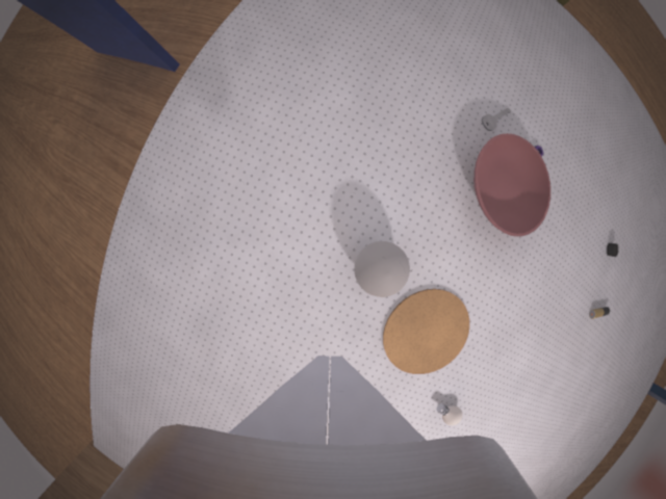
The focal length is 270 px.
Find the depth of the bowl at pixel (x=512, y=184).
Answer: About 9.6 inches from the camera.
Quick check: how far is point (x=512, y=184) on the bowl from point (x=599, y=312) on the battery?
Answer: Somewhere around 10.3 inches.
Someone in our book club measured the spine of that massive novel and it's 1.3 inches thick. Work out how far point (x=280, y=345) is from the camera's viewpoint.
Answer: Approximately 10.3 inches.
